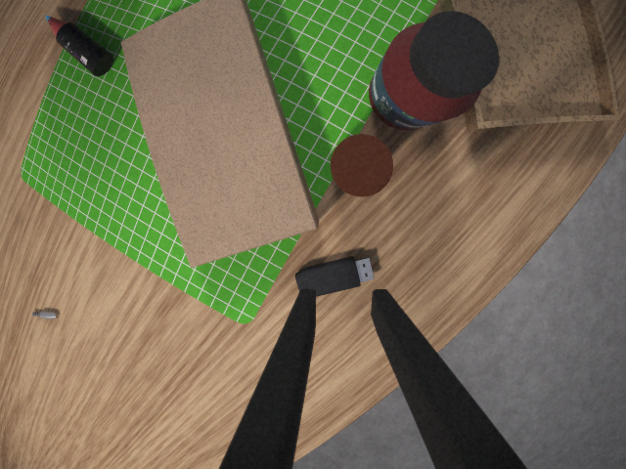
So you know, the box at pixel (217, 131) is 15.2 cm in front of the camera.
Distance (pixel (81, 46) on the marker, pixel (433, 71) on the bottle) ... 18.7 cm
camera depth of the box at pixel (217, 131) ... 15.2 cm
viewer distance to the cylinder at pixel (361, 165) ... 12.2 cm
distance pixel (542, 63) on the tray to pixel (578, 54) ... 3.2 cm
